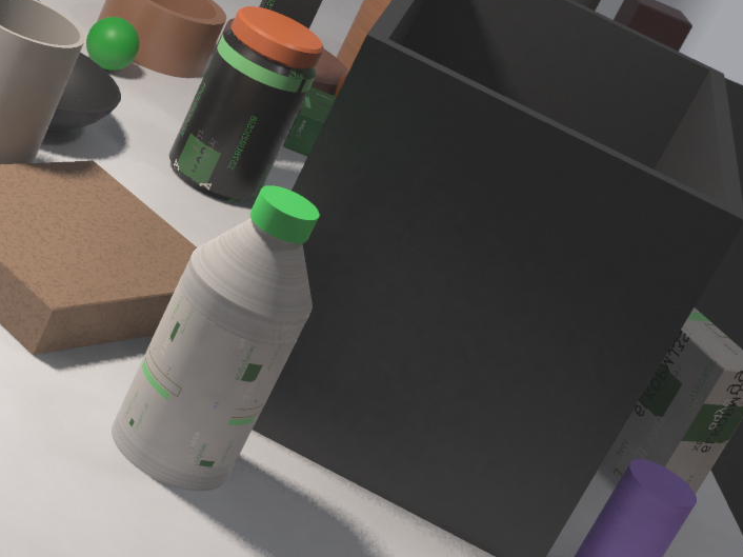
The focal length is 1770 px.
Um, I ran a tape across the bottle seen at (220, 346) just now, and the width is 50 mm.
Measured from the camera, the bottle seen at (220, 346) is 666 mm away.
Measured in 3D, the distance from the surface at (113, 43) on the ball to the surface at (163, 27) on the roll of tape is 52 mm.
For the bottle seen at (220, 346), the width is 50 mm.
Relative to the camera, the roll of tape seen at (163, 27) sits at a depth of 1096 mm.
